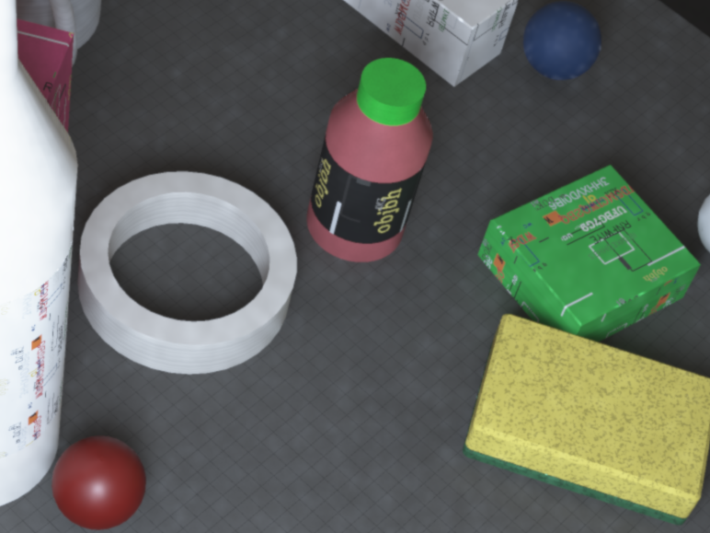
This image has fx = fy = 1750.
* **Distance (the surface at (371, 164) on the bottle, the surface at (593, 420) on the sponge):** 15.6 cm
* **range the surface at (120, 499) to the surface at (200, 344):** 9.2 cm
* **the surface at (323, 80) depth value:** 93.7 cm
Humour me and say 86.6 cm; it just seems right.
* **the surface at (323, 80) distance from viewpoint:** 93.7 cm
